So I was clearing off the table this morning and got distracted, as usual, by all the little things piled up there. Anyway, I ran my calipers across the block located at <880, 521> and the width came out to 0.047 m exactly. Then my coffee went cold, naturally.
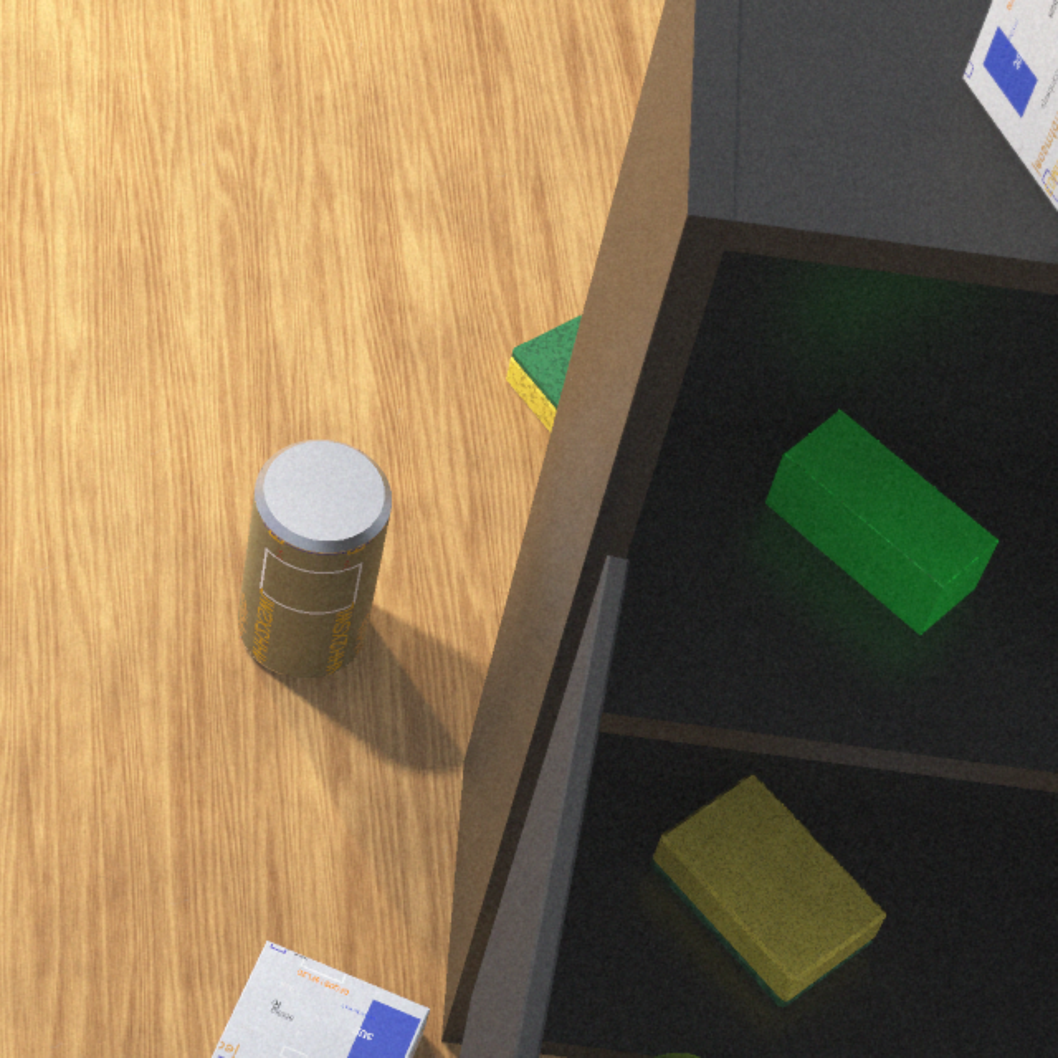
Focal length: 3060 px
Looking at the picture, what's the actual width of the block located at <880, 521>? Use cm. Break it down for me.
Physical size = 4.7 cm, as given
So the width is 4.7 cm.
